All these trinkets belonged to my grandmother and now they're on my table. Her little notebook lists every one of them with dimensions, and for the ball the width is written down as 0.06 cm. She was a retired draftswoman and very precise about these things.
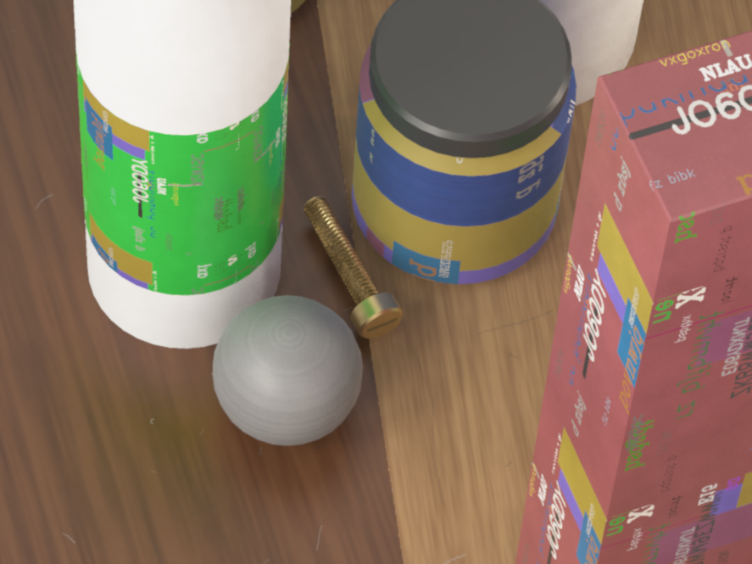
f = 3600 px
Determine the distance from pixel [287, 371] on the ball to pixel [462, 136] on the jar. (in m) 0.11 metres
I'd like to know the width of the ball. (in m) It looks closer to 0.06 metres, so I'd double-check that 0.06 cm.
